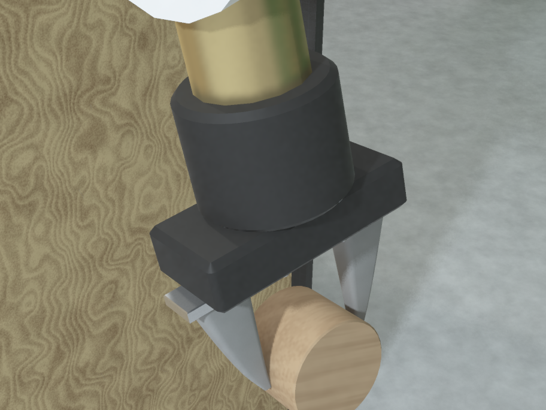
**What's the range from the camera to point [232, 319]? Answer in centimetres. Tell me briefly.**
Along the camera's viewing axis, point [232, 319] is 38.8 centimeters out.

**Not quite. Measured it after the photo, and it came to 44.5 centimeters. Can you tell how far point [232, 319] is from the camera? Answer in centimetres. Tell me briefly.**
The camera is separated from point [232, 319] by 44.5 centimeters.

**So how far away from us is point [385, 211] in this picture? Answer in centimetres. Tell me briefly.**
Measured from the camera, point [385, 211] is 45.8 centimeters away.

